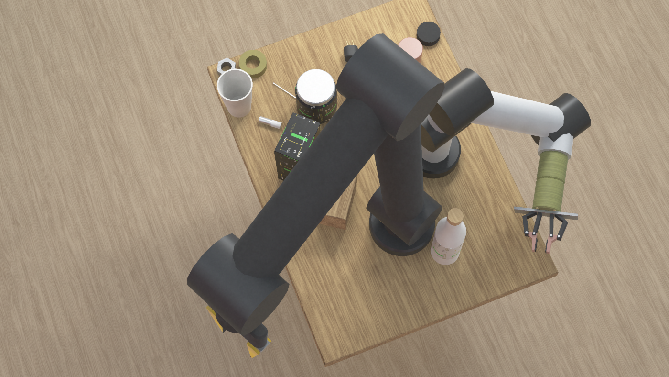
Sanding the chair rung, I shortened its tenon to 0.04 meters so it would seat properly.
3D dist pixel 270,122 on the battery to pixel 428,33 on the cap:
0.41 meters
